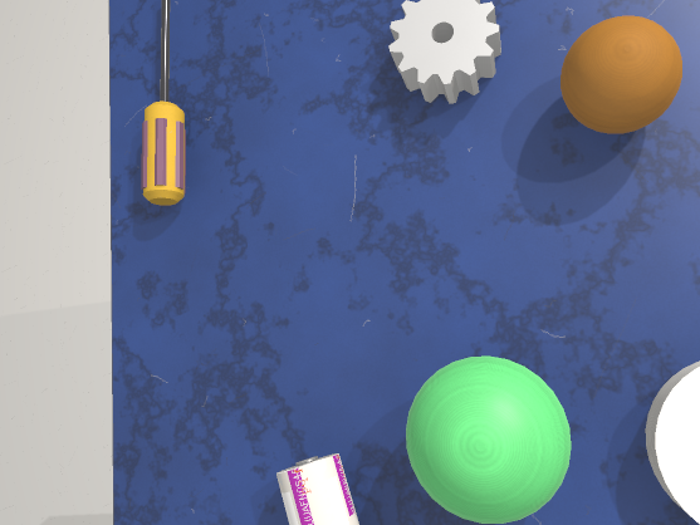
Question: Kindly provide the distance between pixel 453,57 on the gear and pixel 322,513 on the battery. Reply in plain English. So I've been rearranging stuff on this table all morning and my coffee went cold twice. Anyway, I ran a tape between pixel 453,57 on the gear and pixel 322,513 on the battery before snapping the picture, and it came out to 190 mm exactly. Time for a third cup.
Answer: I get 190 mm.

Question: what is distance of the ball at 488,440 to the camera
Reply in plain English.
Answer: It's 195 mm away.

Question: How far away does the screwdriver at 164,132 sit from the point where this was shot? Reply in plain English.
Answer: The depth is 294 mm.

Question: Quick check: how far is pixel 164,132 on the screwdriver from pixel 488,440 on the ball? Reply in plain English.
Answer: I get 201 mm.

